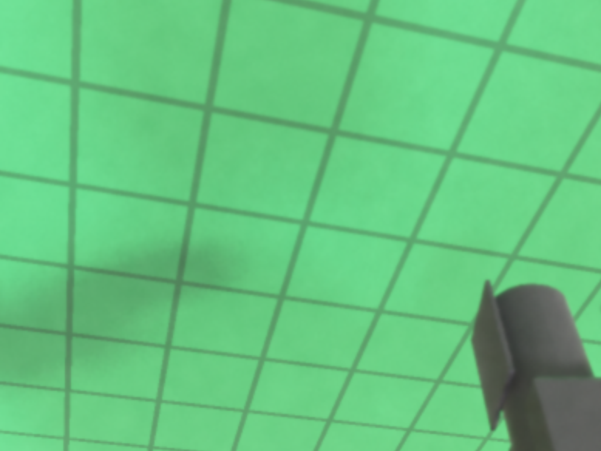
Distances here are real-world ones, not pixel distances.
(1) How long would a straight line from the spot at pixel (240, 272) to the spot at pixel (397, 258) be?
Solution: Between the spot at pixel (240, 272) and the spot at pixel (397, 258), the distance is 1.3 inches.
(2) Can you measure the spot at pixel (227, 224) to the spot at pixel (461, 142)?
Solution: The 3D distance between the spot at pixel (227, 224) and the spot at pixel (461, 142) comes to 1.9 inches.
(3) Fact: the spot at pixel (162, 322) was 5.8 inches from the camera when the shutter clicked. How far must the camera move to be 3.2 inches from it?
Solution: It works out to 2.6 inches.
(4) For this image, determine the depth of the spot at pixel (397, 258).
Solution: The camera sees the spot at pixel (397, 258) at a depth of 5.3 inches.
